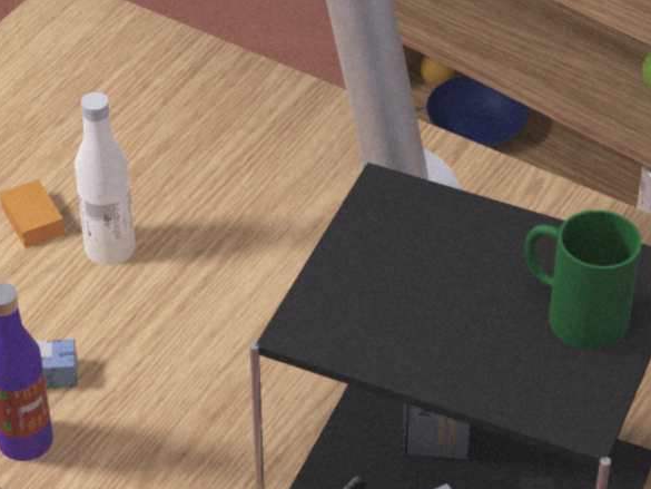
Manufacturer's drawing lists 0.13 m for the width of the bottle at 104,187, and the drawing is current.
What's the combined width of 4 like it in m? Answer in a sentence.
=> It works out to 0.52 m.
